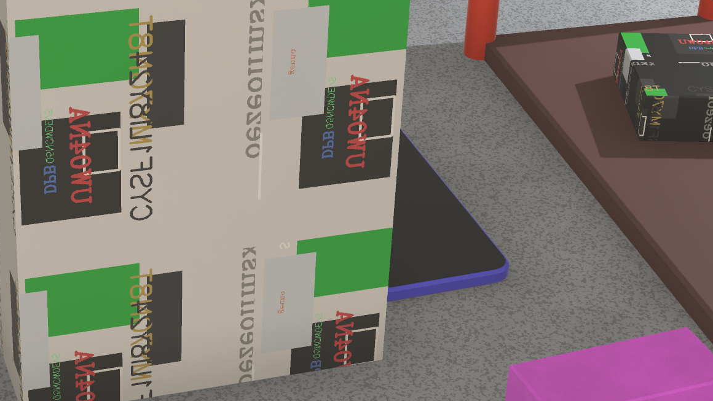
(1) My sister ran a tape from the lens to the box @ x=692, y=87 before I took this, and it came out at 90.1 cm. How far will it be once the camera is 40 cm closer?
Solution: 50.1 cm.
